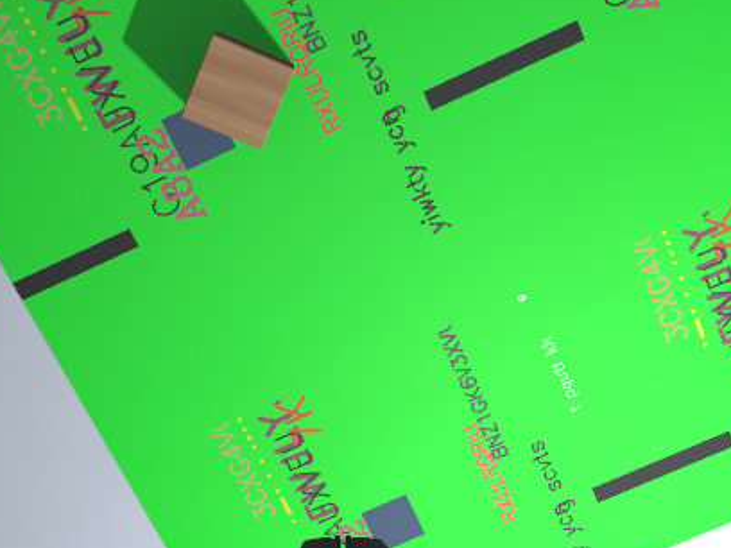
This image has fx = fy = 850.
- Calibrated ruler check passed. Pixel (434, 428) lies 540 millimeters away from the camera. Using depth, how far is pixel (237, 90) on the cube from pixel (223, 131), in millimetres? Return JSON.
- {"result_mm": 22}
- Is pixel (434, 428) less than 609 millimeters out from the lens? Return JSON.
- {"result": true}
